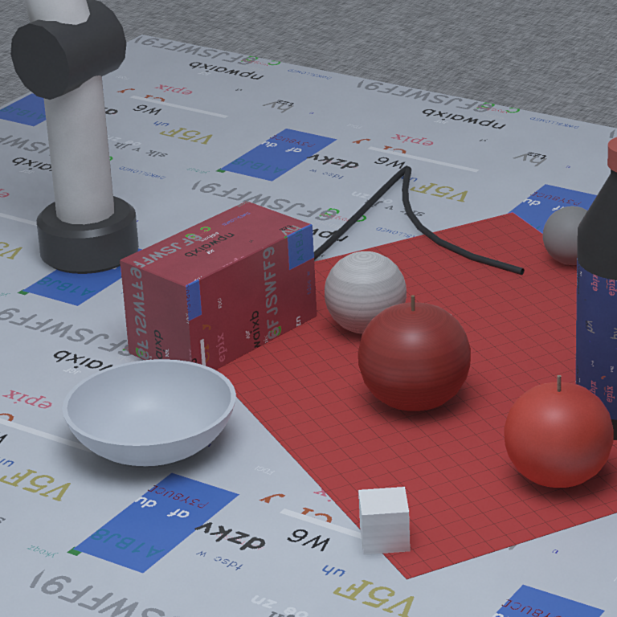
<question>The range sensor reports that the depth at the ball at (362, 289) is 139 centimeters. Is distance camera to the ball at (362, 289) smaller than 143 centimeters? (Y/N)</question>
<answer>Y.</answer>
